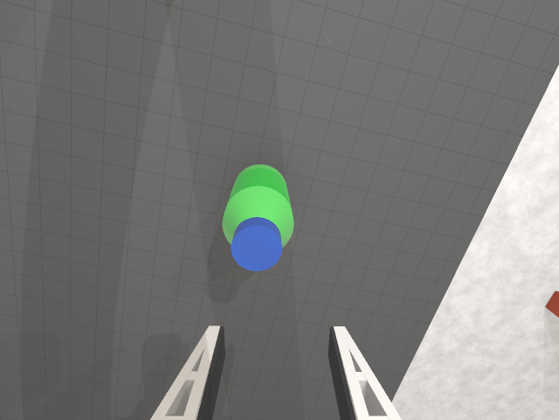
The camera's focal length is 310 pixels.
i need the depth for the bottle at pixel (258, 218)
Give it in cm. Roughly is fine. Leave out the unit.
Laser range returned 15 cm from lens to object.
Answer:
15
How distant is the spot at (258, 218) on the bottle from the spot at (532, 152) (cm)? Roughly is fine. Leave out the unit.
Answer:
107
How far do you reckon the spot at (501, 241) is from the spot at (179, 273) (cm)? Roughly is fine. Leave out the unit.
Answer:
109
